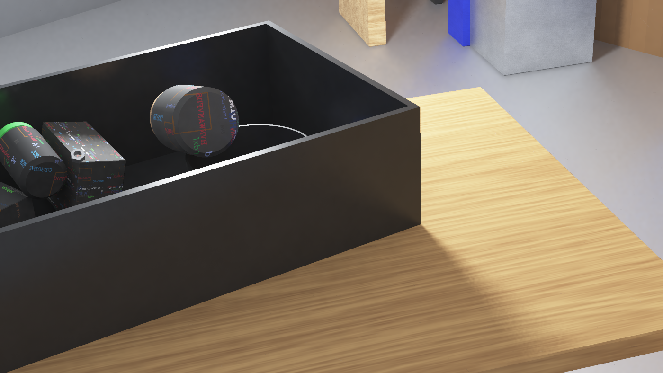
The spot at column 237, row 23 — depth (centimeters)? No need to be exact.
Roughly 404 cm.
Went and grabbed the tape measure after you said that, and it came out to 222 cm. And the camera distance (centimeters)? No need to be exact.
222 cm.
